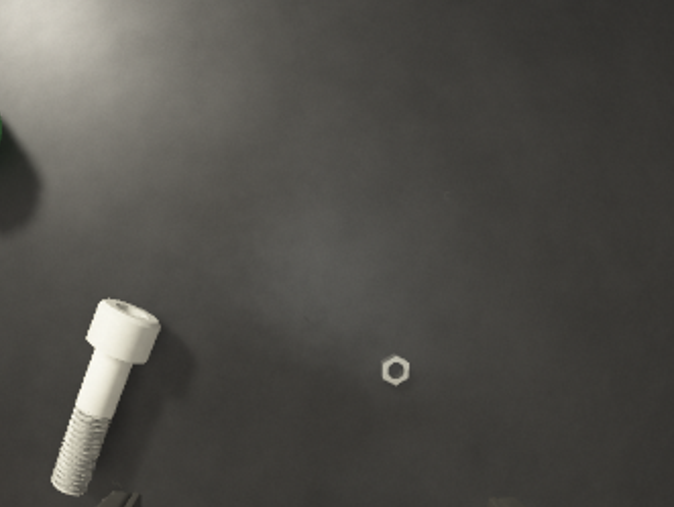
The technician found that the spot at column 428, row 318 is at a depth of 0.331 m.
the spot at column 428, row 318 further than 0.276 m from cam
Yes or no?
yes
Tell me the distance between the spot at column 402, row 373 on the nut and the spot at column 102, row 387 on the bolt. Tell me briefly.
It comes to 0.189 m.
